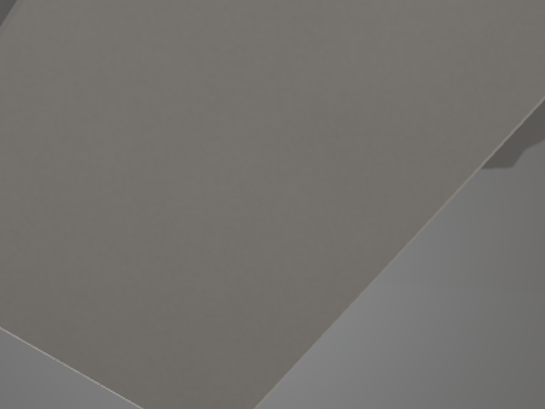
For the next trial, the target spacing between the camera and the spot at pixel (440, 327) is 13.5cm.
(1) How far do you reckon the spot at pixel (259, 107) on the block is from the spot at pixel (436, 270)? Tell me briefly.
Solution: Somewhere around 8.6cm.
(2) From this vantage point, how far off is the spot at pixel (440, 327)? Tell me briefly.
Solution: Estimated at 17.5cm.
